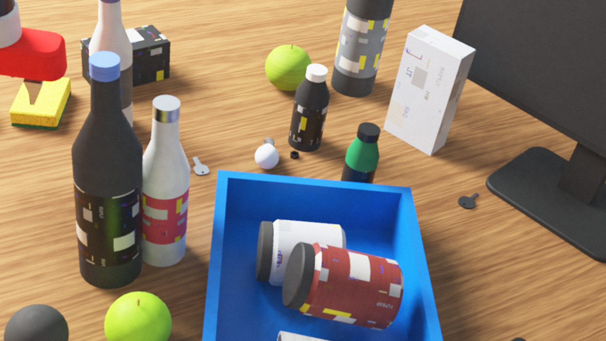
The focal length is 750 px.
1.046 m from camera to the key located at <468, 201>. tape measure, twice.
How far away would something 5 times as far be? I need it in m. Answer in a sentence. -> Going by the figure you gave, it's 5.23 m.
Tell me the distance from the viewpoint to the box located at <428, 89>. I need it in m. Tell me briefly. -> 1.069 m from the camera.
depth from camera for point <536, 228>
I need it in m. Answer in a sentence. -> That's 1.027 m.
